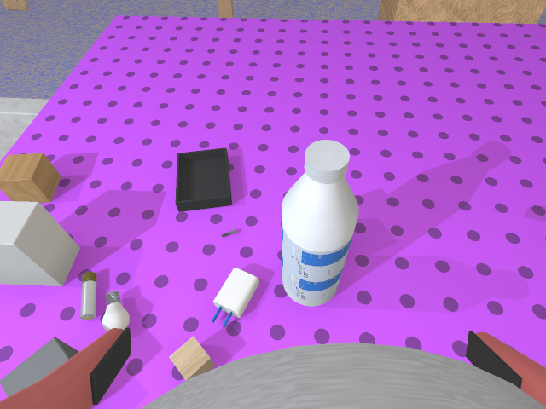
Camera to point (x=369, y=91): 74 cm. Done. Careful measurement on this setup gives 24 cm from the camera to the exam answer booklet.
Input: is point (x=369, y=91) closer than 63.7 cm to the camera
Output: Nope.
